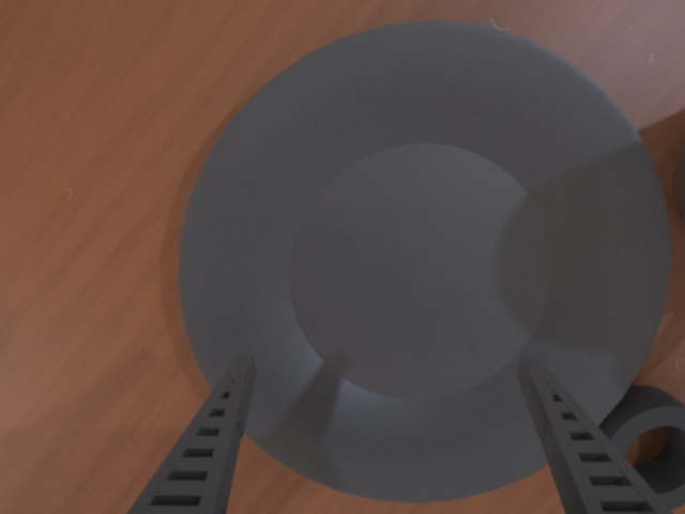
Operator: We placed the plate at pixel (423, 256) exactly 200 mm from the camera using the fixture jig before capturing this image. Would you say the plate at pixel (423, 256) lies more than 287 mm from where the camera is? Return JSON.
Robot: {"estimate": false}
